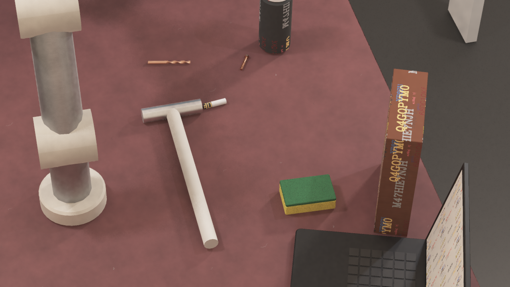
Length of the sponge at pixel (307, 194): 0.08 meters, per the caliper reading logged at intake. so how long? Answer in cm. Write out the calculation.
Actual size ~ 8.0 cm (as stated)
No estimate is needed, so the answer is 8.0 cm.
